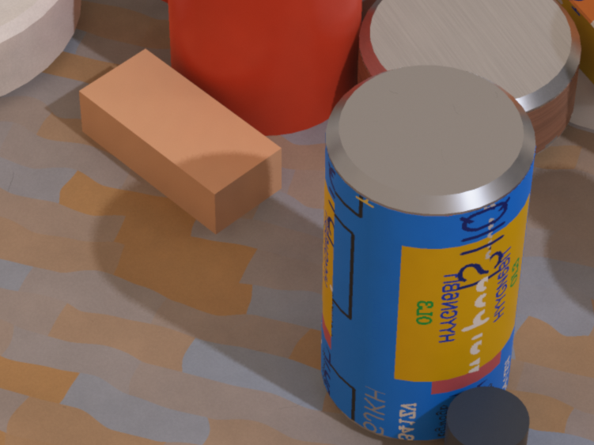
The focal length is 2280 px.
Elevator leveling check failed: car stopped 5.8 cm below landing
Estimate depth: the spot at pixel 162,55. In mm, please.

911

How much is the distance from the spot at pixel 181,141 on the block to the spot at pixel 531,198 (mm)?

134

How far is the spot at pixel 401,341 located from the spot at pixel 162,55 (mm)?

222

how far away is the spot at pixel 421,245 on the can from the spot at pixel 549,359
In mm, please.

123

